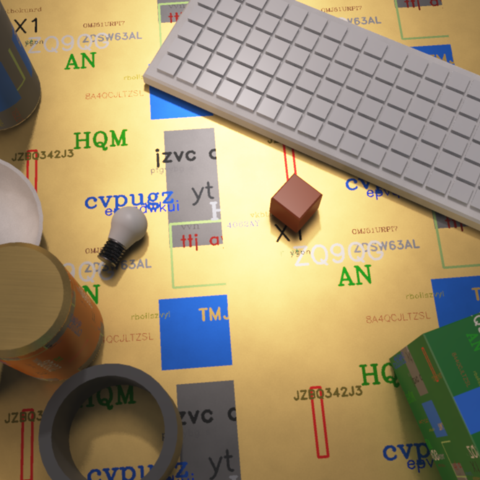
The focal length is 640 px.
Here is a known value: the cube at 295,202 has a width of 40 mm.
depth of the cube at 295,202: 612 mm
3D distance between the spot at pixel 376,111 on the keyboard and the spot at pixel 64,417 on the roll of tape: 428 mm
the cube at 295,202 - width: 40 mm
